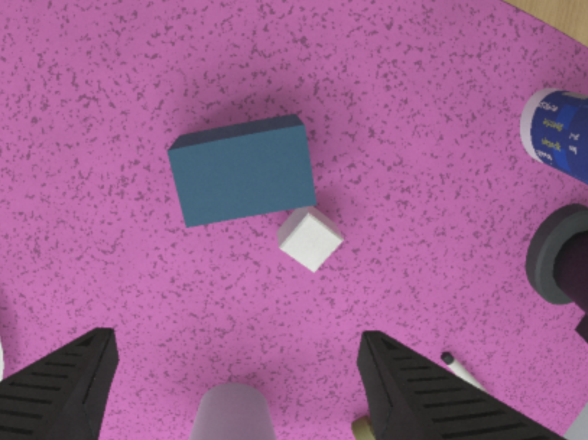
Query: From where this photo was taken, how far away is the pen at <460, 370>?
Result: 38.1 cm
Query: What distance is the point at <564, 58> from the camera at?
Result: 29.8 cm
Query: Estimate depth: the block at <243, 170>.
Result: 25.6 cm
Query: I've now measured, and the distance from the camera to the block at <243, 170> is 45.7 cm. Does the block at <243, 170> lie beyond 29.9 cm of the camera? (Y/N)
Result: Y
